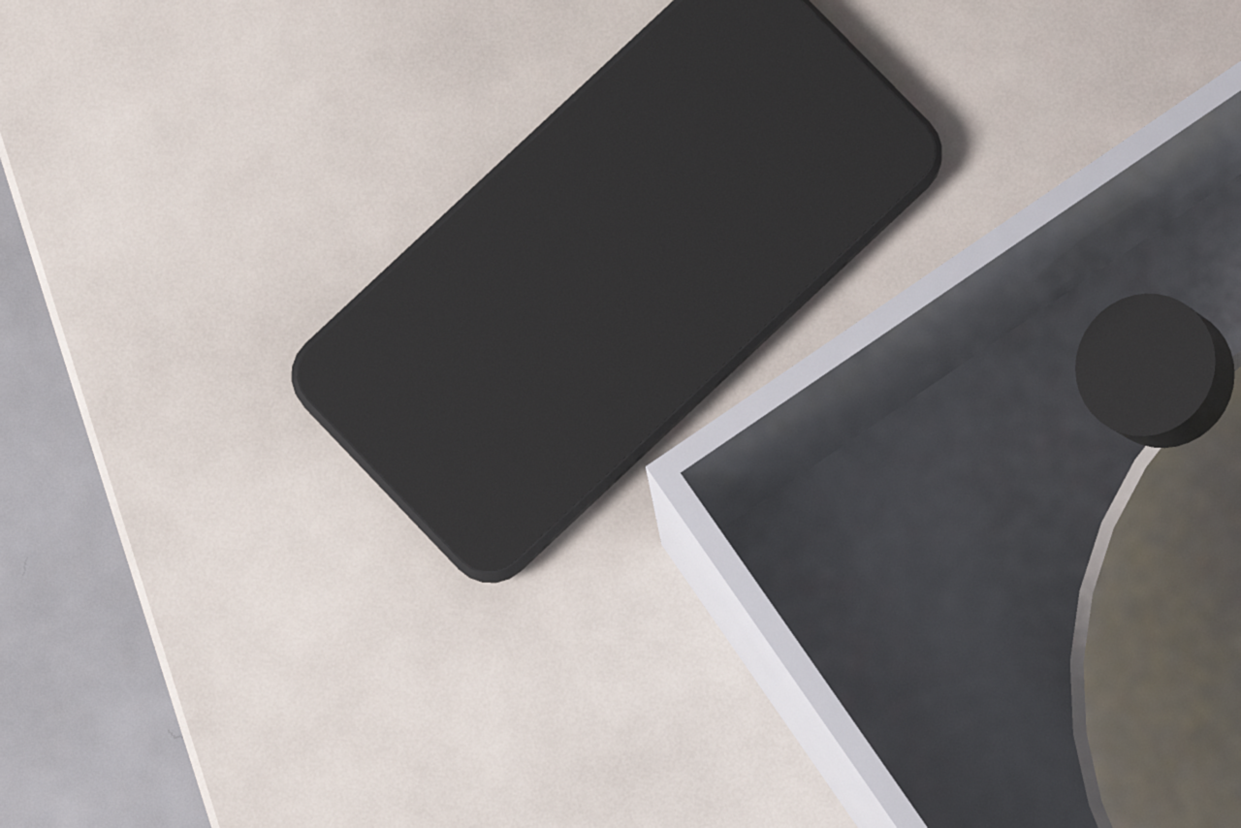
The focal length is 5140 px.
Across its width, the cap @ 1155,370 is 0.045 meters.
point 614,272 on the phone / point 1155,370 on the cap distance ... 0.19 meters
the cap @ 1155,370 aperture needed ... 0.045 meters
